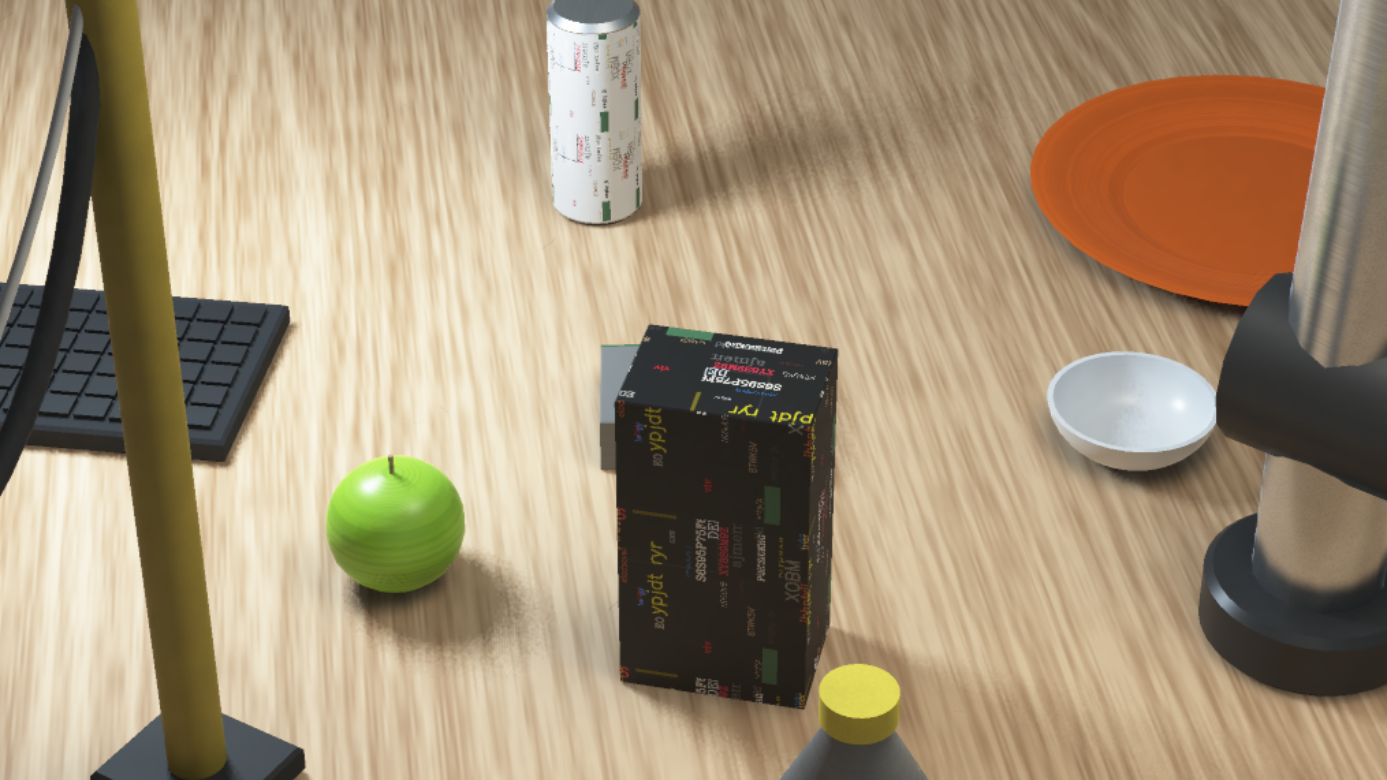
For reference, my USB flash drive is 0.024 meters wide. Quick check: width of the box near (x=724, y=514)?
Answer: around 0.1 meters
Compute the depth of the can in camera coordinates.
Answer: around 1.64 meters
